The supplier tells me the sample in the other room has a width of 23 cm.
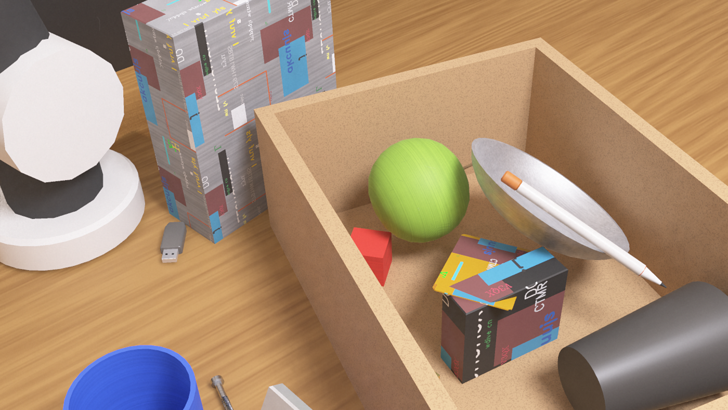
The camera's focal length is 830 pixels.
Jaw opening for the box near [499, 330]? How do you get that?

Depth ≈ 57.9 cm
Endpoints: (441, 342), (565, 282)
Size in pixels = sqrt((565 - 441)^2 + (342 - 282)^2) = 138 px
Actual size = depth * size in pixels / focal length = 57.9 * 138 / 830 = 9.6 cm
